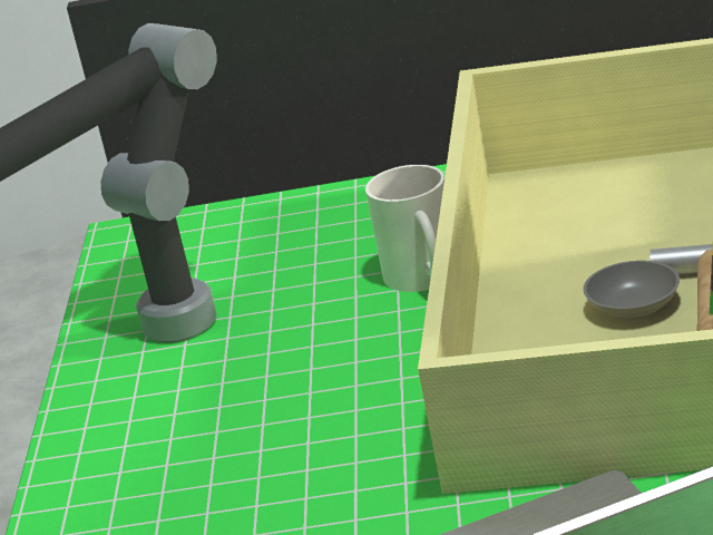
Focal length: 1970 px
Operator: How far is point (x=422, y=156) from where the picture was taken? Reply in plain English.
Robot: About 7.9 ft.
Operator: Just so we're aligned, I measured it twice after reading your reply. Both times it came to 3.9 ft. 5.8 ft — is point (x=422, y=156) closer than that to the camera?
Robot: Yes
